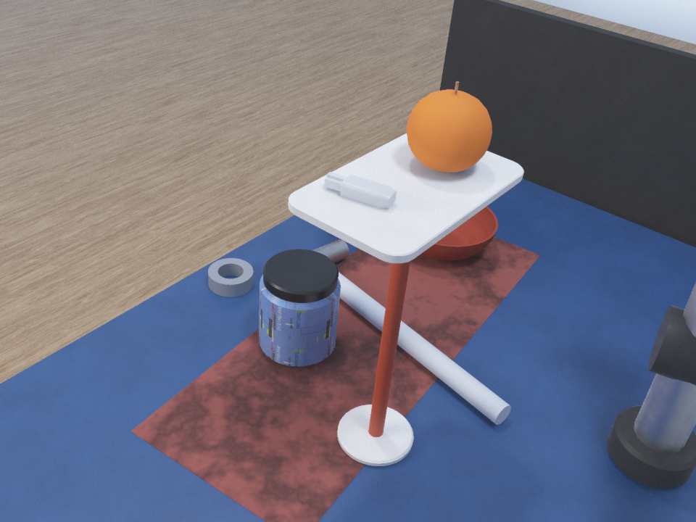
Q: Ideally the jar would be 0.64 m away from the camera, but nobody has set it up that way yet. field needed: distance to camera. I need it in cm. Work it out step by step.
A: Real size ~ 12.9 cm
Endpoints: (298, 366), (300, 249)
Size in the image = sqrt((300 - 298)**2 + (366 - 249)**2) = 117 px
Focal length ~ 740 px
Depth = focal length * real size / size in the image = 740 * 12.9 / 117 = 81.6 cm
